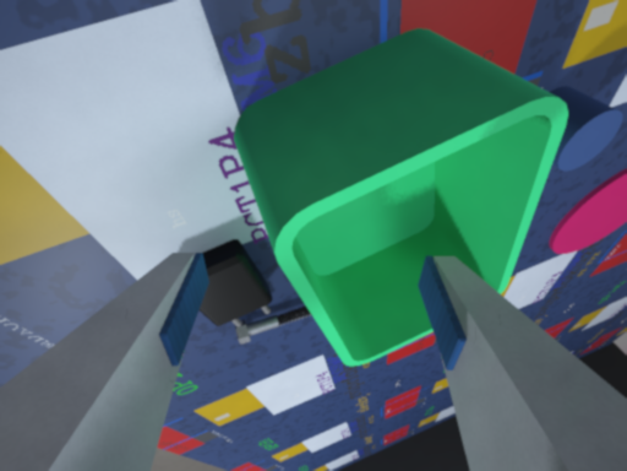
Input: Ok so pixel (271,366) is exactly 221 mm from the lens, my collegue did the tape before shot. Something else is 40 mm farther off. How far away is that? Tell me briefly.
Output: That comes to 261 mm.
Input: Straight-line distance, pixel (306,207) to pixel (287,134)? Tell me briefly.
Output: The Euclidean distance from pixel (306,207) to pixel (287,134) measures 26 mm.
